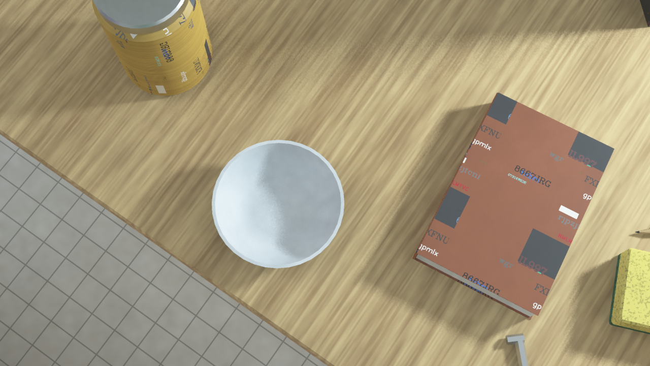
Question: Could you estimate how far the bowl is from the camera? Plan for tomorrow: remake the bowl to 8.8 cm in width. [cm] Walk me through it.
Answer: Physical size ≈ 12.1 cm
Opposite edges: (212, 209), (343, 198)
Size in pixels = √((343 - 212)² + (209 - 198)²) = 131 px
Focal length ≈ 850 px
Distance = focal length · physical size / size in pixels = 850 · 12.1 / 131 = 78.5 cm
